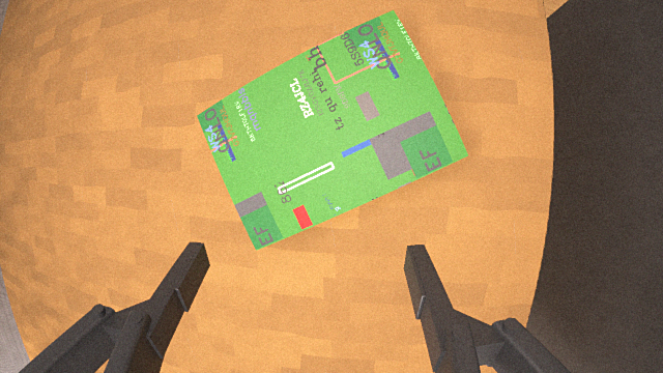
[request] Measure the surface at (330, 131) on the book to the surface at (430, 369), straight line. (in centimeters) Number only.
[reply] 23.4
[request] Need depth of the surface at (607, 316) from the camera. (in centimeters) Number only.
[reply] 39.2
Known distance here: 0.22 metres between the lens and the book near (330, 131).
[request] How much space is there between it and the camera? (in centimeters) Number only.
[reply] 22
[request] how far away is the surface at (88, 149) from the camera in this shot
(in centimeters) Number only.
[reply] 27.7
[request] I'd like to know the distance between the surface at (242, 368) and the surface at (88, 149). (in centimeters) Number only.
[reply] 29.1
